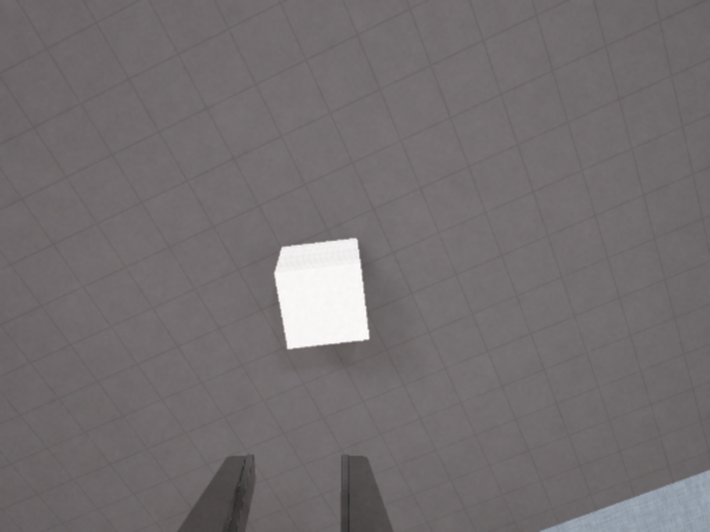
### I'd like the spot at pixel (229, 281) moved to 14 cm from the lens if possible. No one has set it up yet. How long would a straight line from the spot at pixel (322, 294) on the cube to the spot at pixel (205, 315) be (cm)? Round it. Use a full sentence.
The straight-line distance between the spot at pixel (322, 294) on the cube and the spot at pixel (205, 315) is 6 cm.

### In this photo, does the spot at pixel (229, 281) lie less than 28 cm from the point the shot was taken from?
yes

